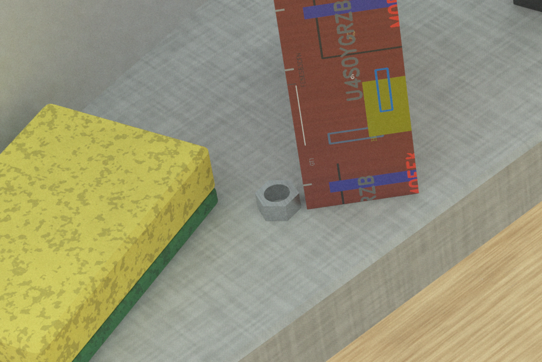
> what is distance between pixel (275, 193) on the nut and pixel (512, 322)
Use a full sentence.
Measured in 3D, the distance from pixel (275, 193) on the nut to pixel (512, 322) is 1.237 meters.
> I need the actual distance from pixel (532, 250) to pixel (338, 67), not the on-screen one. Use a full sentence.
Taking depth into account, pixel (532, 250) and pixel (338, 67) are 1.34 meters apart.
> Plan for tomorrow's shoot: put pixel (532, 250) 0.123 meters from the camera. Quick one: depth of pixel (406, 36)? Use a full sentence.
The range from the camera to pixel (406, 36) is 0.813 meters.
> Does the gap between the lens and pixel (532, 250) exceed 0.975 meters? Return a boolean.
true
